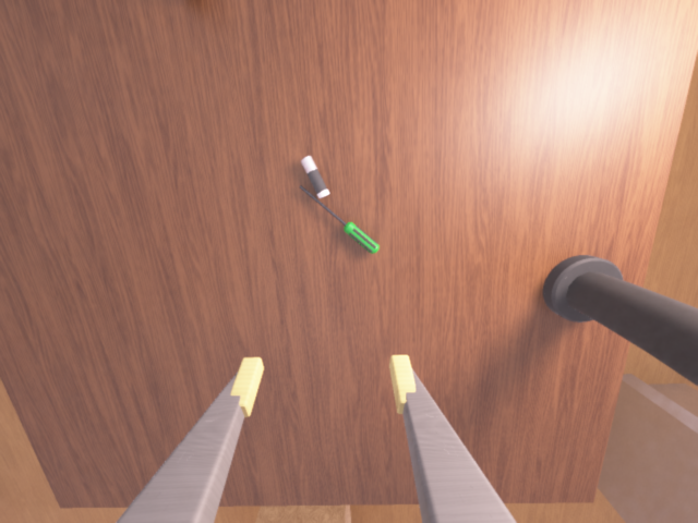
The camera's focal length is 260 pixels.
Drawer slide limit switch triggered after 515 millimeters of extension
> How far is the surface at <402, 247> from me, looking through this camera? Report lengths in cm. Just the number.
35.5
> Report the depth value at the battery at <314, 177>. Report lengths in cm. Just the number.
32.2
